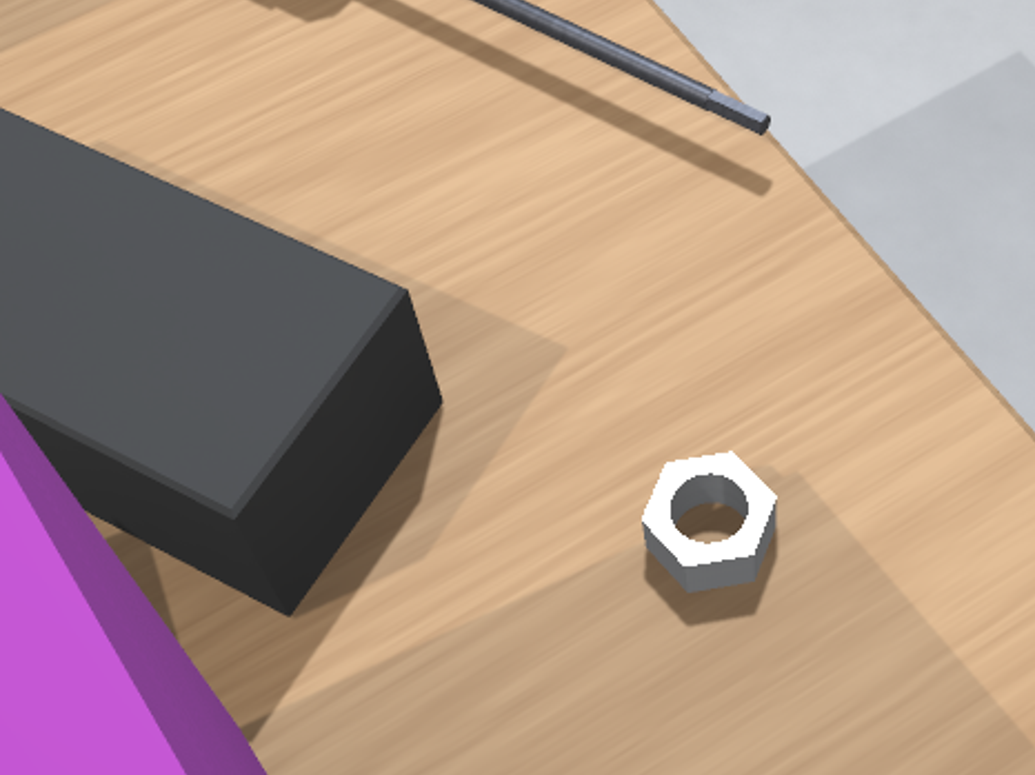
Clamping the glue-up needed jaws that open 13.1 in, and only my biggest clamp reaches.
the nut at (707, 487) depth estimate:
9.8 in
